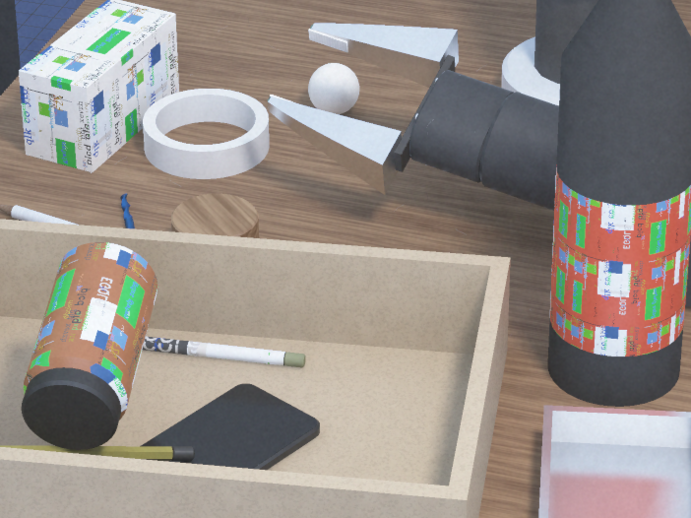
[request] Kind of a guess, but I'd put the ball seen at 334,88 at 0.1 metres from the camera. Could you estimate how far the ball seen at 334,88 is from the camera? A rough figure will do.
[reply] approximately 2 metres
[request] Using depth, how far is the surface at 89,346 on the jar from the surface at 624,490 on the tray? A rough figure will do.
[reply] approximately 0.3 metres
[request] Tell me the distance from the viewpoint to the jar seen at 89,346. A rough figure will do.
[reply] approximately 1.6 metres
